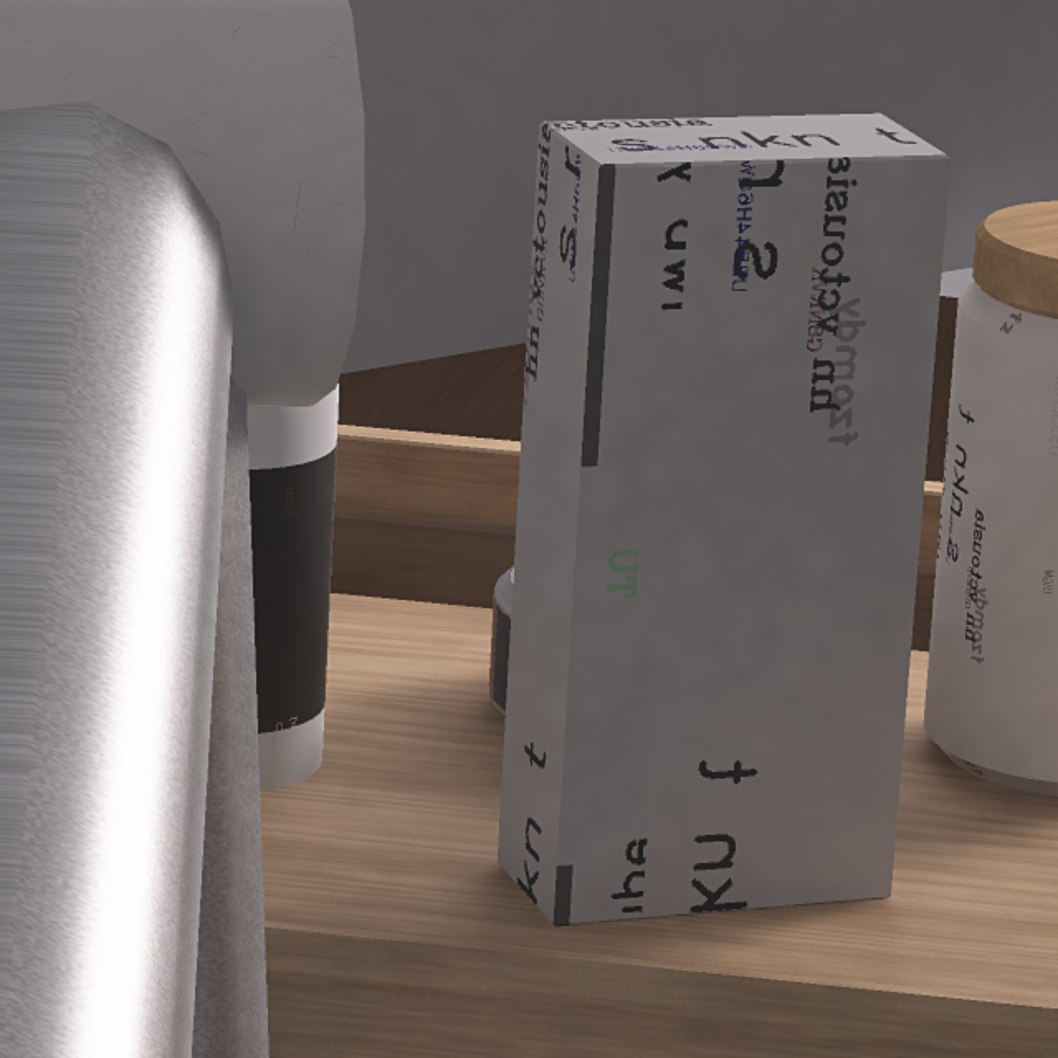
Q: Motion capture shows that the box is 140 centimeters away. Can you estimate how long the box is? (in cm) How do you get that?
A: Depth ≈ 140.0 cm (as stated)
Endpoints: (701, 913), (746, 117)
Size in the image = √((746 - 701)² + (913 - 117)²) = 797 px
Focal length ≈ 5270 px
Real size = depth × size in the image / focal length = 140.0 × 797 / 5270 = 21.2 cm
